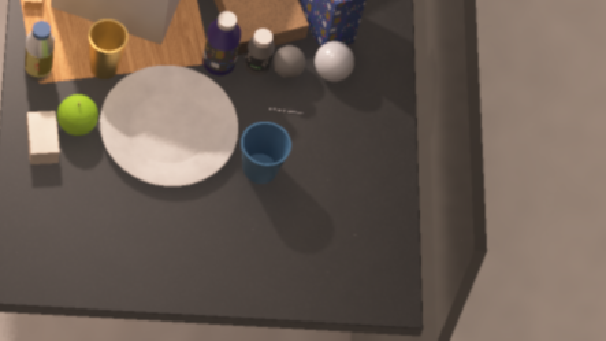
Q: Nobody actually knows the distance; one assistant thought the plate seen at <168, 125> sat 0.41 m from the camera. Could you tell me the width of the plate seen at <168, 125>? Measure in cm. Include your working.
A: Distance ≈ 422.0 cm
Endpoints: (100, 125), (237, 125)
Apparent span = 237 − 100 = 137 px
Focal length ≈ 2560 px
Actual span = distance × apparent span / focal length = 422.0 × 137 / 2560 = 22.6 cm
